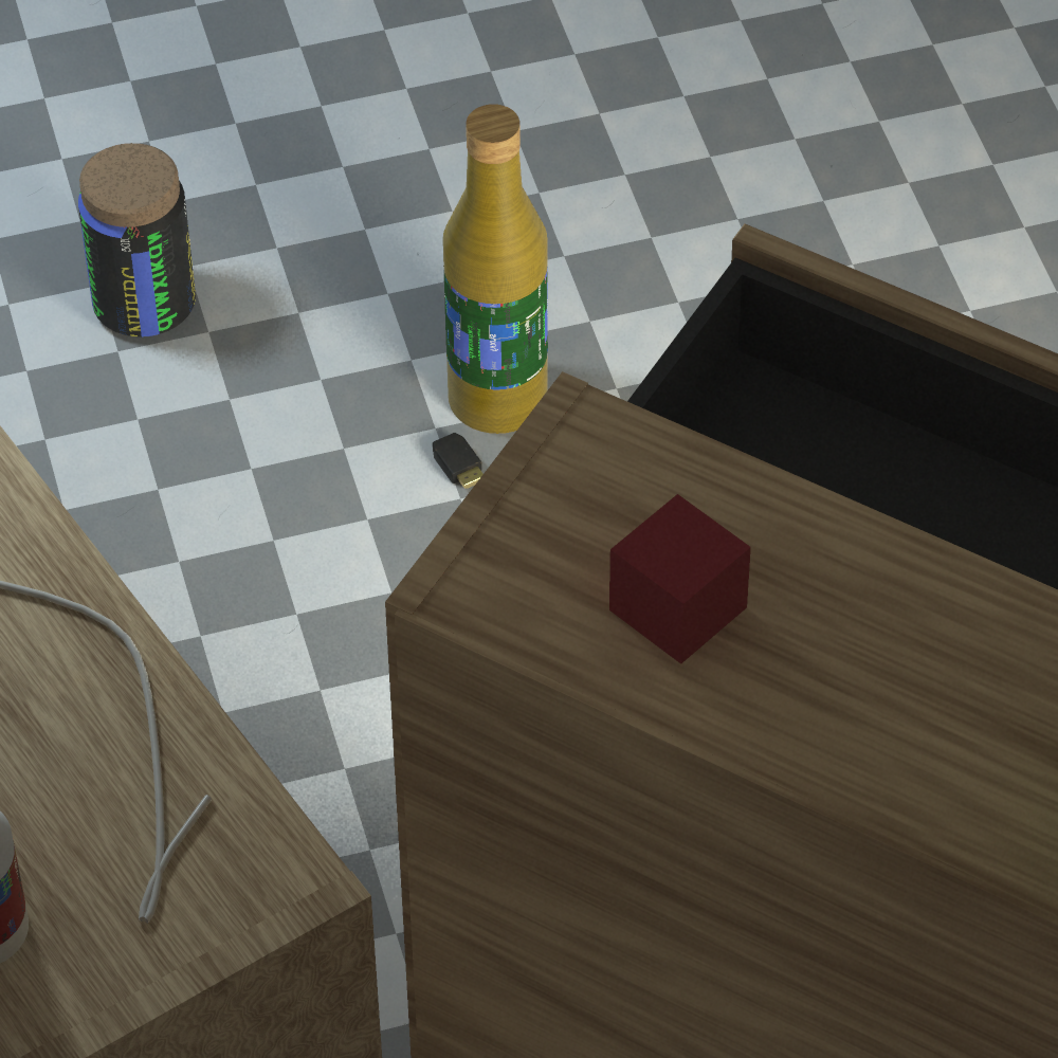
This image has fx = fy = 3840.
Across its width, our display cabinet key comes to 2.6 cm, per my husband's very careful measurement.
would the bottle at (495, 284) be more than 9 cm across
nope
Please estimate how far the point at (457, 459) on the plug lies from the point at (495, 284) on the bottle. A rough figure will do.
~13 cm
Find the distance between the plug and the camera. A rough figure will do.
~226 cm
